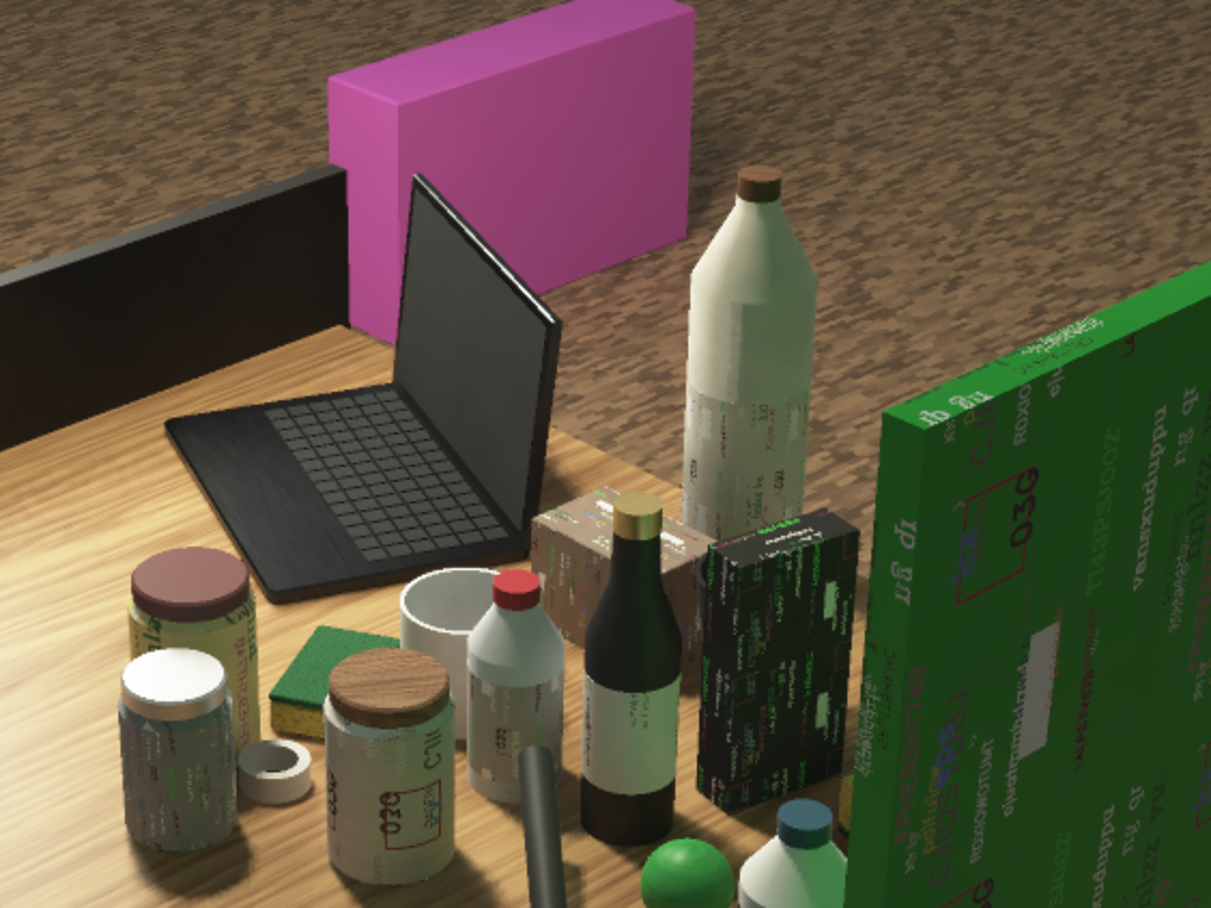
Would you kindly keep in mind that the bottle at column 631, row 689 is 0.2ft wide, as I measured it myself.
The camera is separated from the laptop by 8ft.
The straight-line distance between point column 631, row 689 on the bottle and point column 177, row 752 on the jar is 1ft.
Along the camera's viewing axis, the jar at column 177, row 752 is 6.2ft out.
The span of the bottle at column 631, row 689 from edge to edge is 0.2ft.
